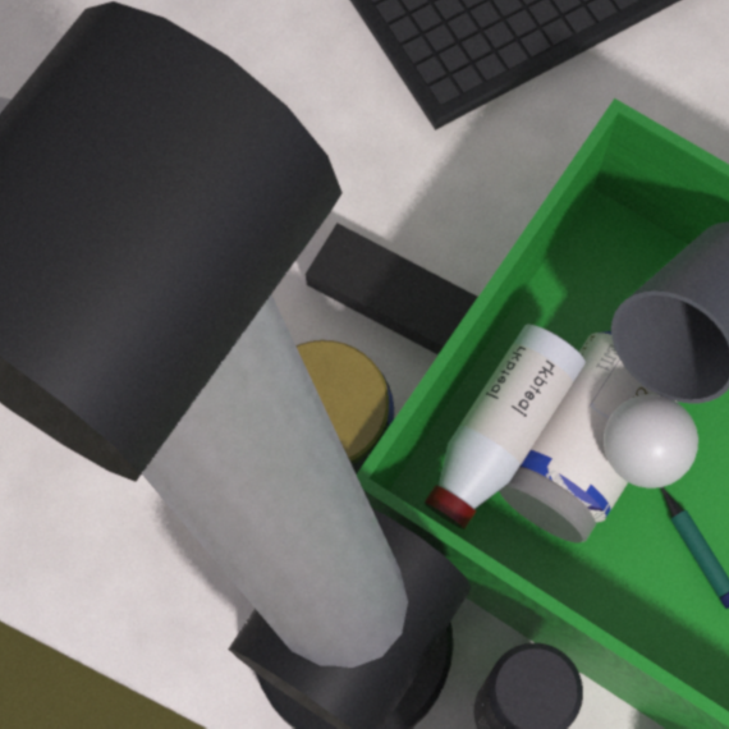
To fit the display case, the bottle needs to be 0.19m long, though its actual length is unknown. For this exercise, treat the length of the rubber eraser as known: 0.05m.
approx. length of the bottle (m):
0.131
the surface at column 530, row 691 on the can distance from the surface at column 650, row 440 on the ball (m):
0.166
